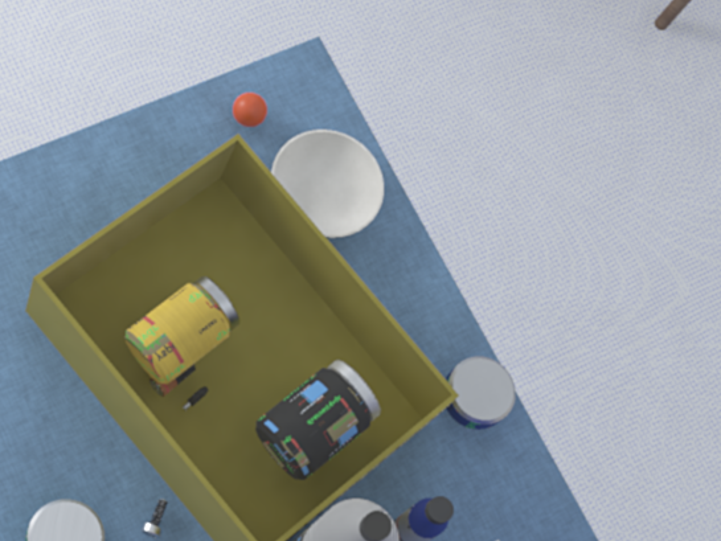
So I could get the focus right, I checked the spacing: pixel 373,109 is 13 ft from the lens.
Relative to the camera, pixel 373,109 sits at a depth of 13 ft.
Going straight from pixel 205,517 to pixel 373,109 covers 6 ft.
